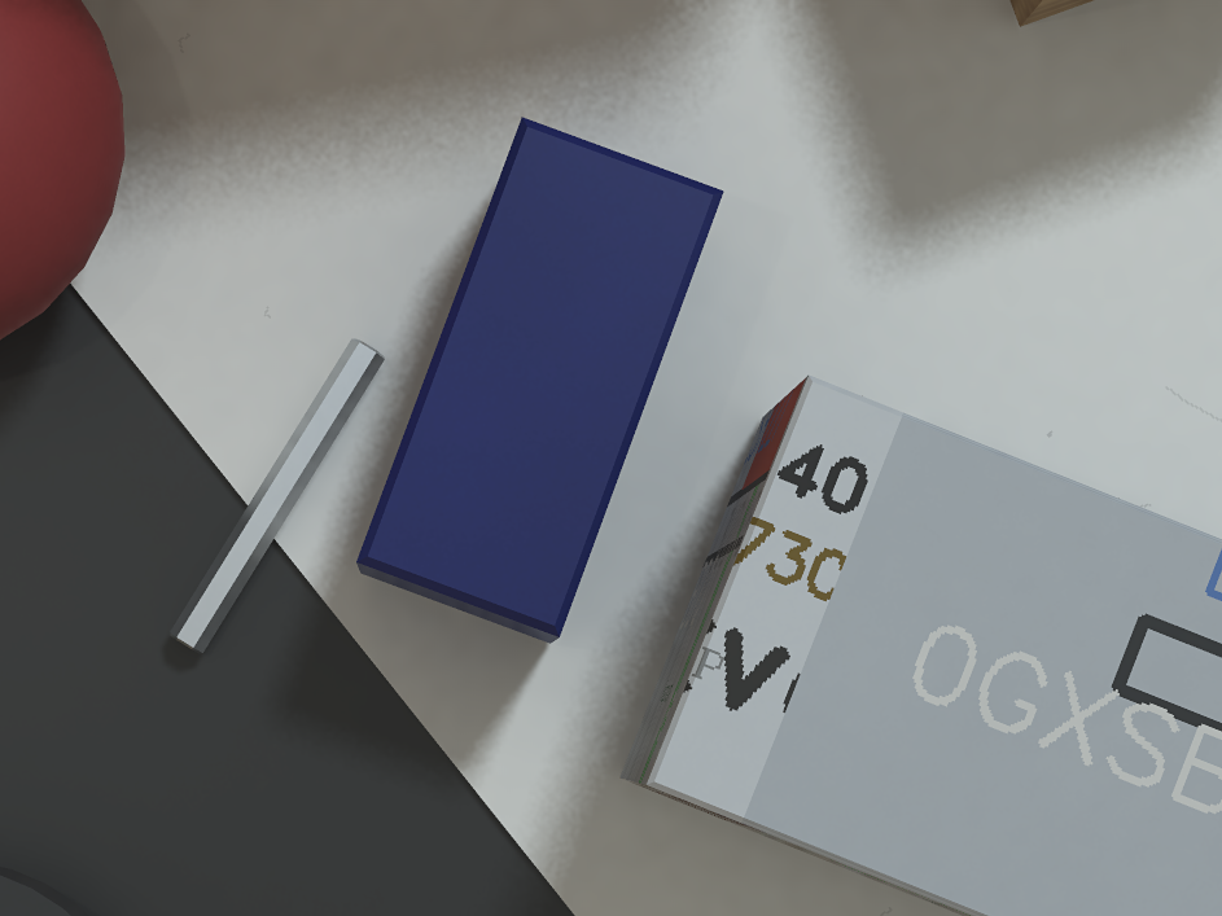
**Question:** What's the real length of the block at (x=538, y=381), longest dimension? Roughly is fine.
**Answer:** 7 cm

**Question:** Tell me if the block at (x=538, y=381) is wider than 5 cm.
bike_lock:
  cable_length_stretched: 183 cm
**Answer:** no

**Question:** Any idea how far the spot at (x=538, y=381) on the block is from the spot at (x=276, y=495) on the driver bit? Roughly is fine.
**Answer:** 6 cm

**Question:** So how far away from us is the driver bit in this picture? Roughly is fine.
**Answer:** 57 cm

